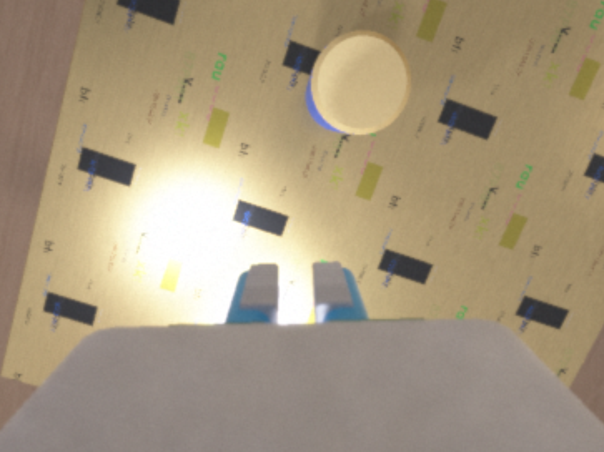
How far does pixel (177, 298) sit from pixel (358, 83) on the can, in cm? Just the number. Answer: 28.6
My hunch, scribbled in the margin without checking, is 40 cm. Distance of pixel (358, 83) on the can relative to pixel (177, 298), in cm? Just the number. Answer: 28.6
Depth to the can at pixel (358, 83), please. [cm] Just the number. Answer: 26.9
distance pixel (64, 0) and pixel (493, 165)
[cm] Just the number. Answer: 117
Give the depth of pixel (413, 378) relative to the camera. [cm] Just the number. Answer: 6.1
